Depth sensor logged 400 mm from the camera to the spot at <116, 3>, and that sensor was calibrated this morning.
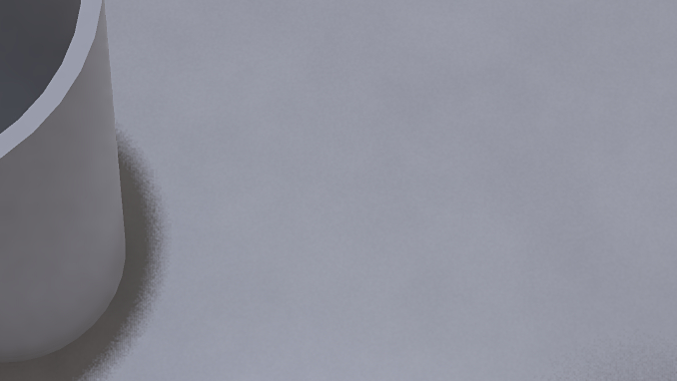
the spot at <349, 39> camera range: 395 mm
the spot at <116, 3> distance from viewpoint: 400 mm
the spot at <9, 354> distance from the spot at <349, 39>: 120 mm
